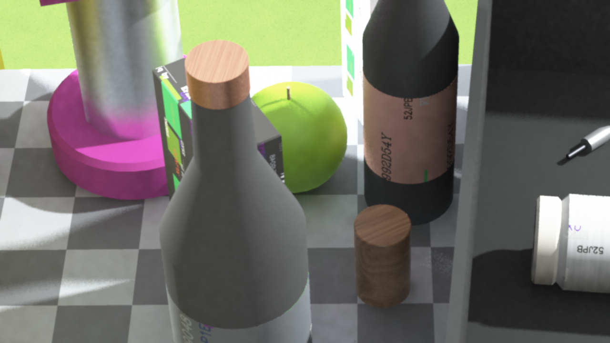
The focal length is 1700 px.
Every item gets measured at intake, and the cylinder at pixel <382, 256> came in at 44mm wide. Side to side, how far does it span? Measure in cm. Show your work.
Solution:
Physical size ~ 4.4 cm (given)
There's nothing to calculate: the width is 4.4 cm.
